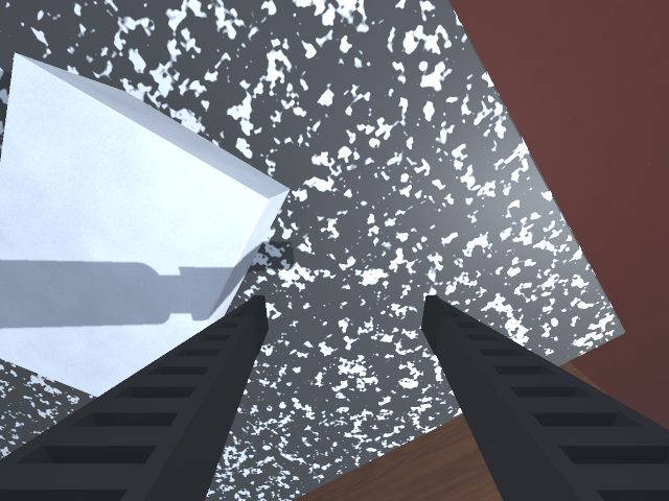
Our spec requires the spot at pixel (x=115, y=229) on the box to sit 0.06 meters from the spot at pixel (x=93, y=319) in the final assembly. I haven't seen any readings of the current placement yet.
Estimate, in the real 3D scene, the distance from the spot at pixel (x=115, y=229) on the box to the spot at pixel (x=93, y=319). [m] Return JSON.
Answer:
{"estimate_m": 0.054}
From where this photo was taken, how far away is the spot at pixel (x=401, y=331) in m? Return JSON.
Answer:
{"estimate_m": 0.184}
